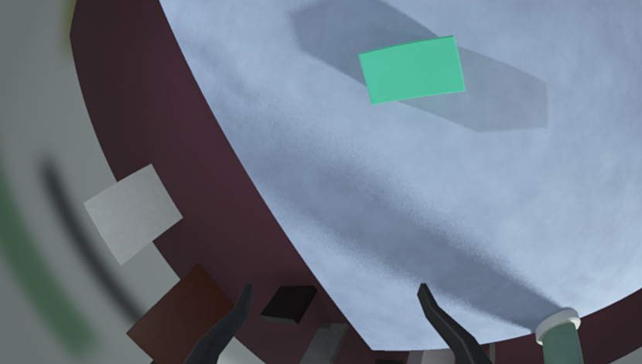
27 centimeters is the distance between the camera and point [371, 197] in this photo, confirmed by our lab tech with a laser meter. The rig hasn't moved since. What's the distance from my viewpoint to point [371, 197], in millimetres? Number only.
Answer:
270
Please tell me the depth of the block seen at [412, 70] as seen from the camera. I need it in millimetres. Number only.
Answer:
146
